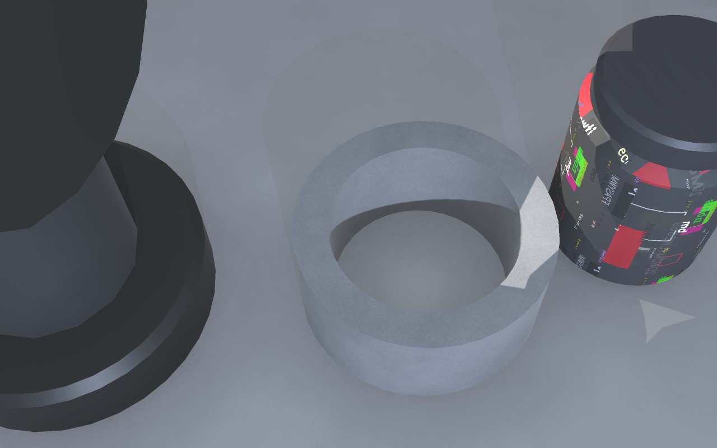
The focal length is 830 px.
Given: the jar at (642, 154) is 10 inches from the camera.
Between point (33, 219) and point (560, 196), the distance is 7 inches.
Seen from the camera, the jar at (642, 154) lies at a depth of 10 inches.
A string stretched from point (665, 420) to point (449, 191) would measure 4 inches.
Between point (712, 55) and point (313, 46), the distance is 7 inches.
